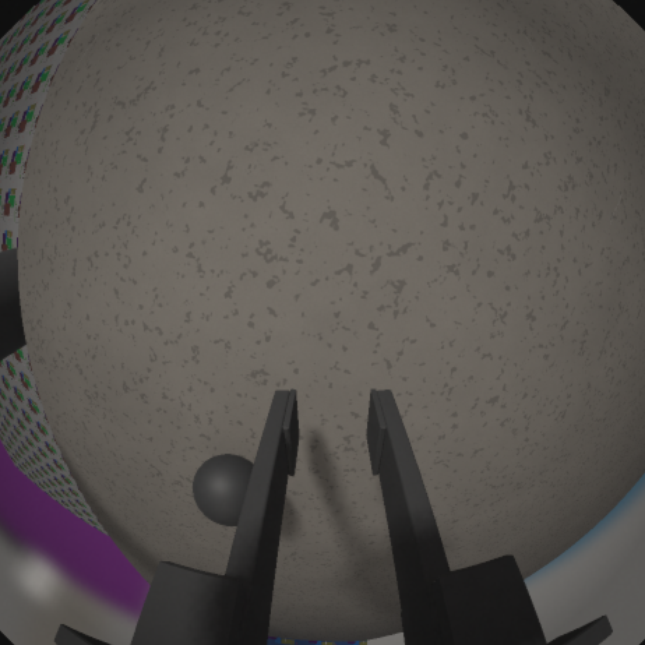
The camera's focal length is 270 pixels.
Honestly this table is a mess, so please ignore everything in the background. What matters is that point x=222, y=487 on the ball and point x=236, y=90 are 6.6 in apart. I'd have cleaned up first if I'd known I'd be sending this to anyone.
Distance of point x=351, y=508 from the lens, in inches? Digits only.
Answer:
5.9
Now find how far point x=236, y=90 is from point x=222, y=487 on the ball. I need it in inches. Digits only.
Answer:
6.6
